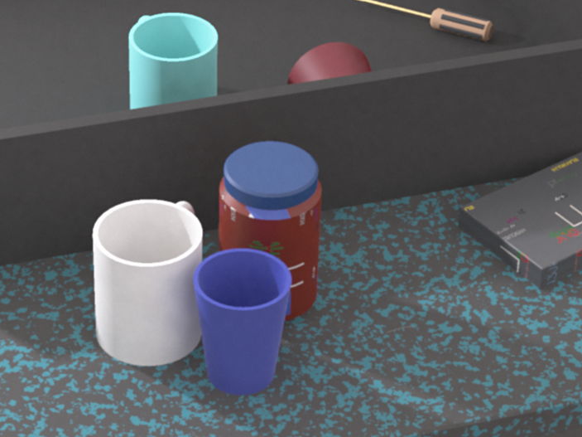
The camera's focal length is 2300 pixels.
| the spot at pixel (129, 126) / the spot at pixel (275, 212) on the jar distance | 15 cm |
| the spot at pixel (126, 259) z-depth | 174 cm |
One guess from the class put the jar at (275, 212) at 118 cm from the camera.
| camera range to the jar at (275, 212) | 168 cm |
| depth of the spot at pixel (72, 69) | 201 cm |
